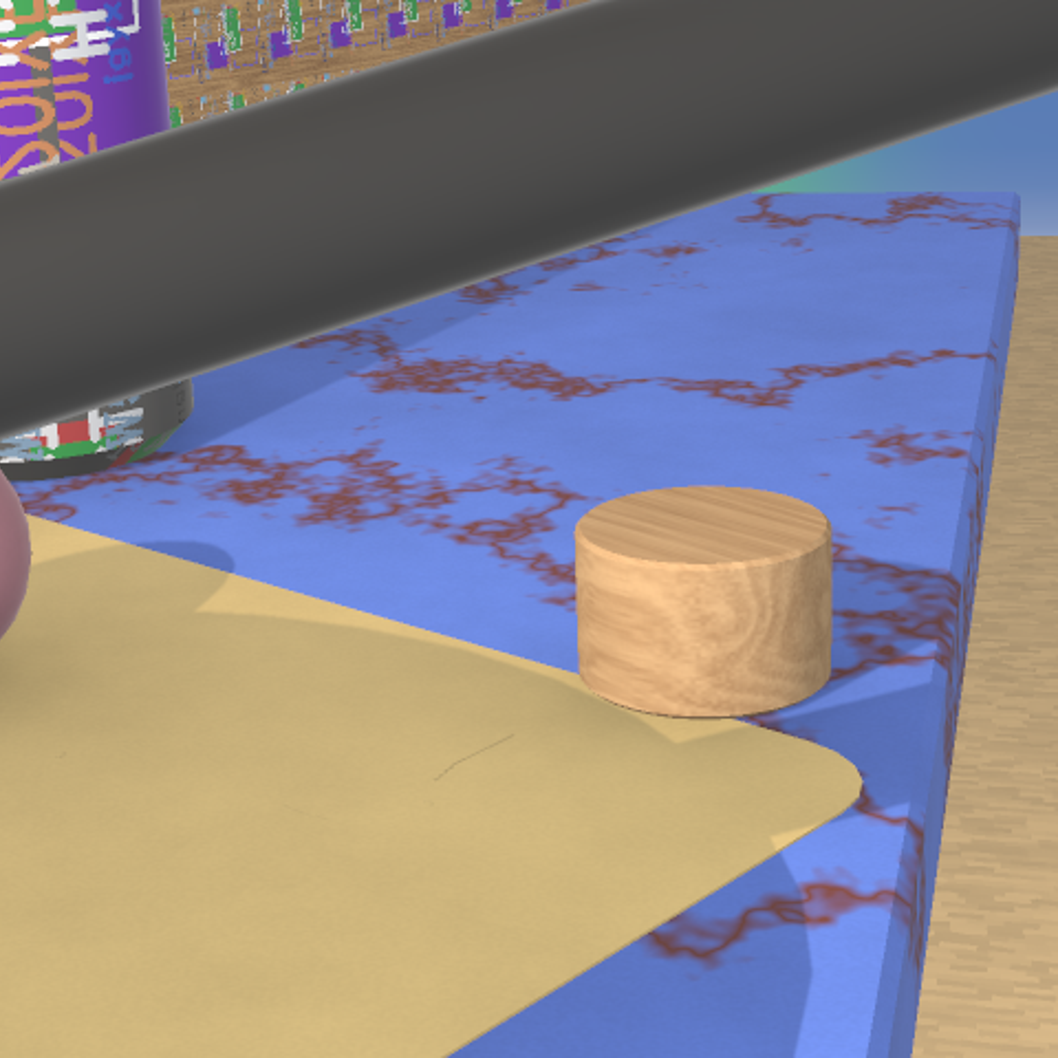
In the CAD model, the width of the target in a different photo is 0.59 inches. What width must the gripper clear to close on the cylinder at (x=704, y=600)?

I'd estimate 1.4 inches.

